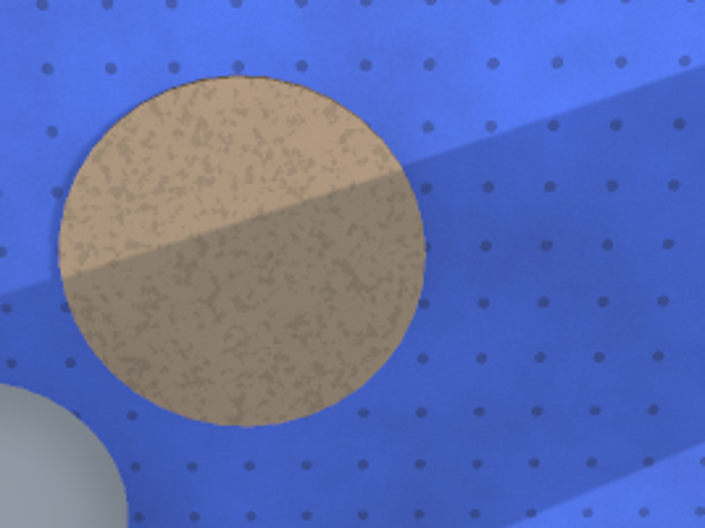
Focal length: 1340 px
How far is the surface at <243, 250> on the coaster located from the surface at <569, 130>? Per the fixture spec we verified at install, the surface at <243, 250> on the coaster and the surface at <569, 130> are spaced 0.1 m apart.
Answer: 0.1 m
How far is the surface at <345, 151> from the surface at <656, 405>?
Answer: 0.127 m
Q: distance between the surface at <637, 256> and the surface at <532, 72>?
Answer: 0.064 m
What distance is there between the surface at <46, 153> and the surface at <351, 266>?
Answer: 0.094 m
